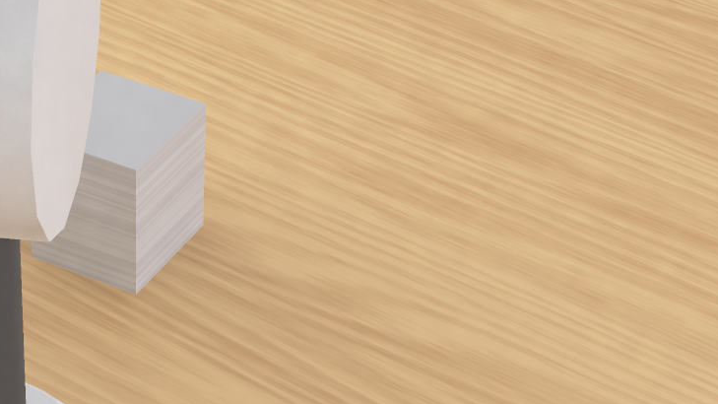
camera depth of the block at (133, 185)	560 millimeters
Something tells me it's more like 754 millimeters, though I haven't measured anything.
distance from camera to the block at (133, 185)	560 millimeters
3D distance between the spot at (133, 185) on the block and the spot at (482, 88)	158 millimeters
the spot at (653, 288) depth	598 millimeters
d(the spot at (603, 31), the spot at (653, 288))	141 millimeters
